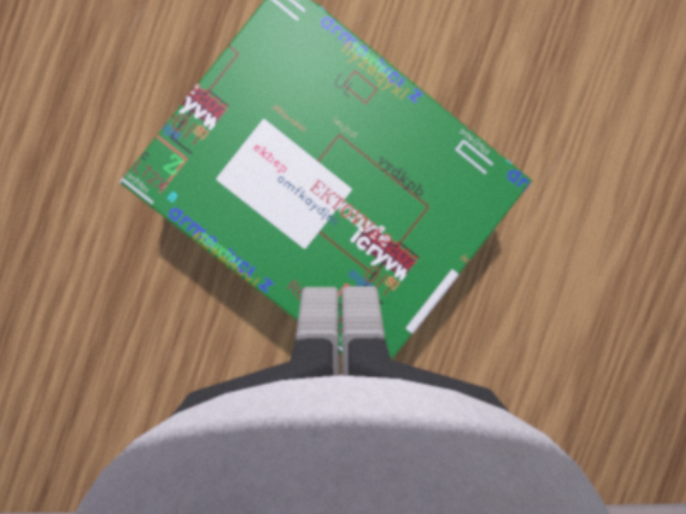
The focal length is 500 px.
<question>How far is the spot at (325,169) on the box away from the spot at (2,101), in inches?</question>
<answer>roughly 5.4 inches</answer>
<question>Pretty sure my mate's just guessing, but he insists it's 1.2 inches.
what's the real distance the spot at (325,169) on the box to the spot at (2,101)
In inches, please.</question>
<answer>roughly 5.4 inches</answer>
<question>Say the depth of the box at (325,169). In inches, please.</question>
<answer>roughly 6 inches</answer>
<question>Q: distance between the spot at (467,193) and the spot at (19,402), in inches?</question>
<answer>roughly 7.4 inches</answer>
